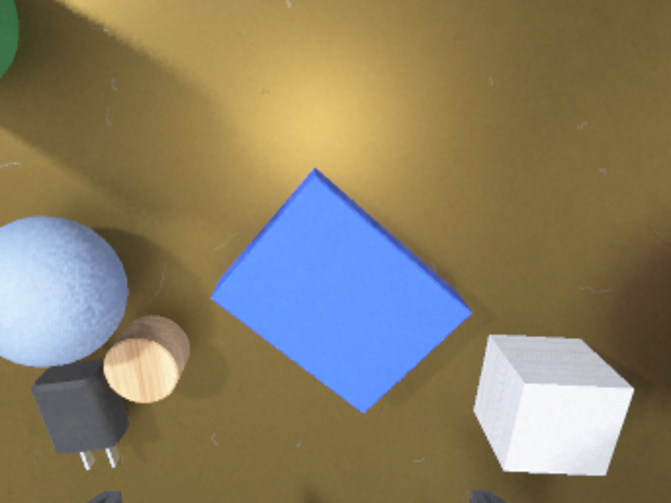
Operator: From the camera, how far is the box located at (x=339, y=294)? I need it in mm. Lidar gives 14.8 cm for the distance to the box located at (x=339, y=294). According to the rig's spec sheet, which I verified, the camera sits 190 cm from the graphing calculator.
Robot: 148 mm
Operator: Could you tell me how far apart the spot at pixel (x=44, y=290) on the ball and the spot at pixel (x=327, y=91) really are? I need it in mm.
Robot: 93 mm
